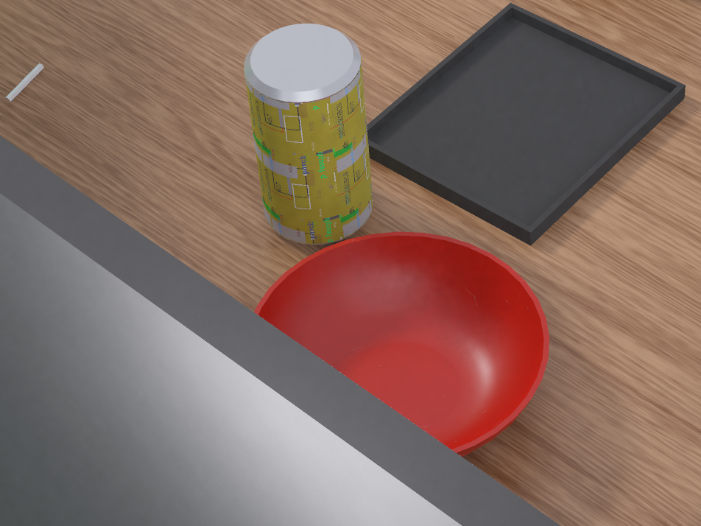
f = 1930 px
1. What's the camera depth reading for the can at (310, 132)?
107.8 centimetres
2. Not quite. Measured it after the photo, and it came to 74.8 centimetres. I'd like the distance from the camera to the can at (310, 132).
74.8 centimetres
